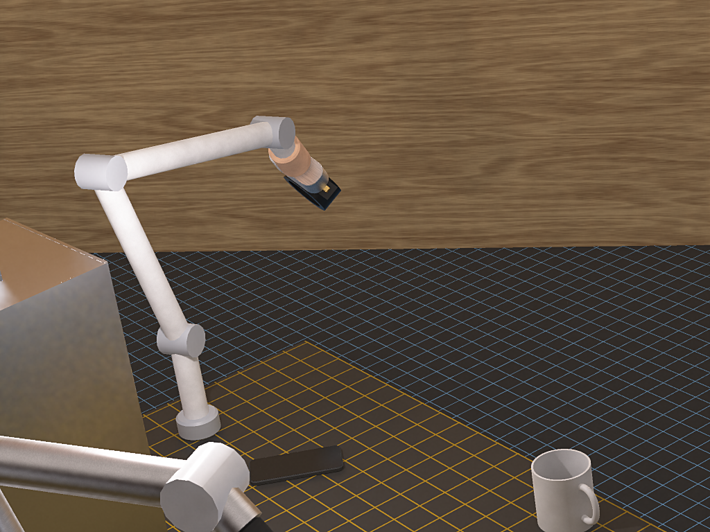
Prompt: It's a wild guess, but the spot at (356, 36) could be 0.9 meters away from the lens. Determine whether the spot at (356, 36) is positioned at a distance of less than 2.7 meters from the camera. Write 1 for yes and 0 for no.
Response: 0

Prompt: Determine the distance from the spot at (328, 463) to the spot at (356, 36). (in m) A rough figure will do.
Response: 2.3

